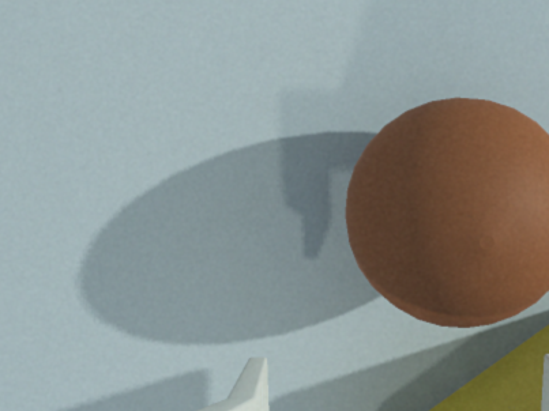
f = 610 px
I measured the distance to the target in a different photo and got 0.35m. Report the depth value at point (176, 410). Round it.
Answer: 0.2m.
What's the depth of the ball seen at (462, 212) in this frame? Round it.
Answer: 0.12m.
